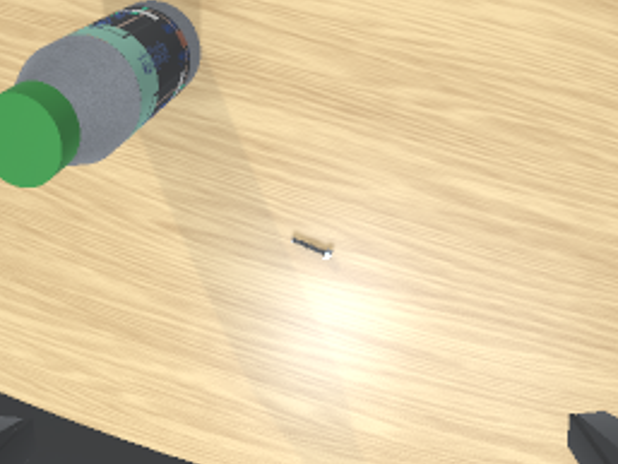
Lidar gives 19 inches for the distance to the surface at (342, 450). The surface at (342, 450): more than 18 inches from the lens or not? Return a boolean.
true
